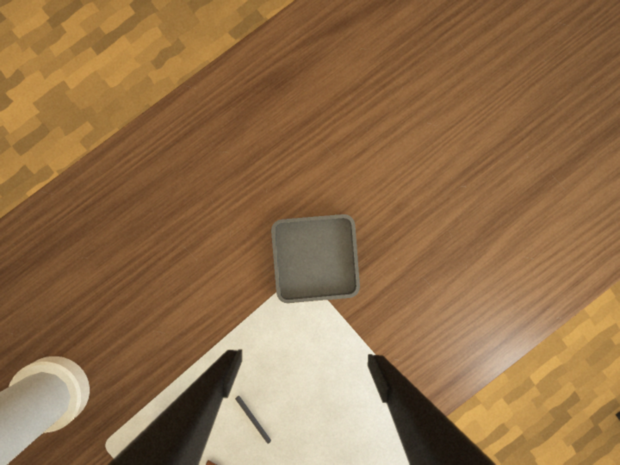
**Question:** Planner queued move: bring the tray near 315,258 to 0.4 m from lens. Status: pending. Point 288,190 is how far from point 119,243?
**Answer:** Roughly 0.23 m.

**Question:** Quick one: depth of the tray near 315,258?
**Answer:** That's 0.47 m.

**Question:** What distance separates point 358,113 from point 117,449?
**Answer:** Somewhere around 0.55 m.

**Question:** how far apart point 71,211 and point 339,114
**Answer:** Close to 0.37 m.

